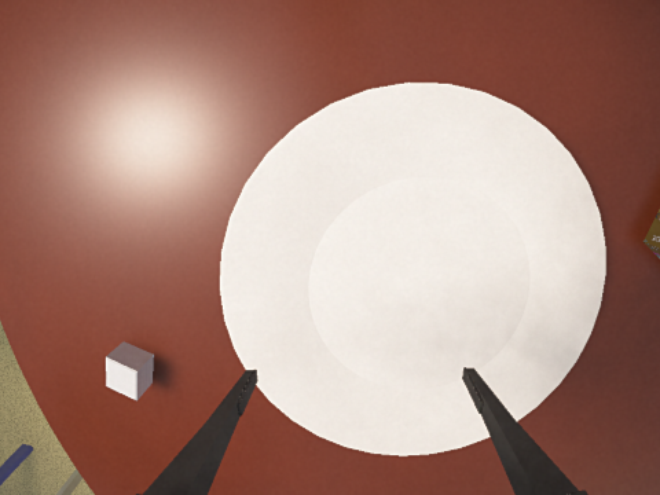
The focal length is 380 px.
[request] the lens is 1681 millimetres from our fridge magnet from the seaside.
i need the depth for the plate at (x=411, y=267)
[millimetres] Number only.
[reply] 225
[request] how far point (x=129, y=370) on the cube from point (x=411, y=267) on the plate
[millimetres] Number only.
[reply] 208
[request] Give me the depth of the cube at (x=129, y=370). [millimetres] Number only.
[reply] 234
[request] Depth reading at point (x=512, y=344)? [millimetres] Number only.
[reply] 231
